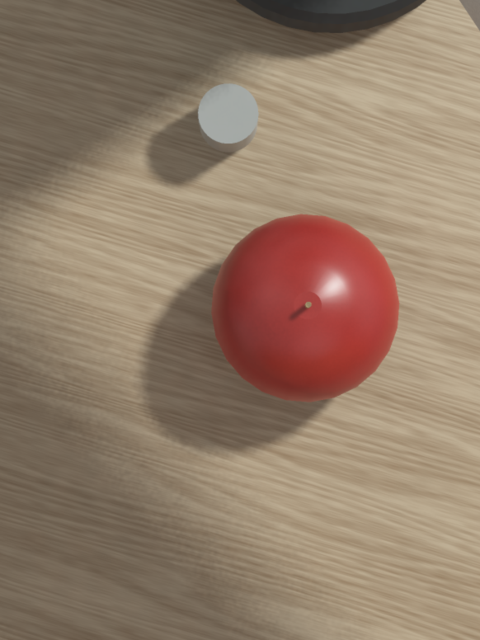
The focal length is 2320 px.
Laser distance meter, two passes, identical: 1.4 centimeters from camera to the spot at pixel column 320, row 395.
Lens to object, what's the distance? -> I think there's been a mix-up: it looks like 102.1 centimeters, not 1.4 centimeters.
